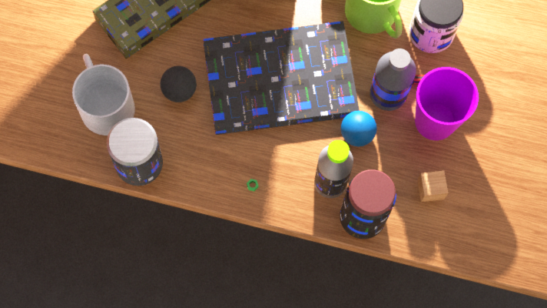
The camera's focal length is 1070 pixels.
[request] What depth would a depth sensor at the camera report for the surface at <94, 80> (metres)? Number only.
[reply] 1.66
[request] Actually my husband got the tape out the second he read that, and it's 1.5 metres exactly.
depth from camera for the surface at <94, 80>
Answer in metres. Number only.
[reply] 1.5
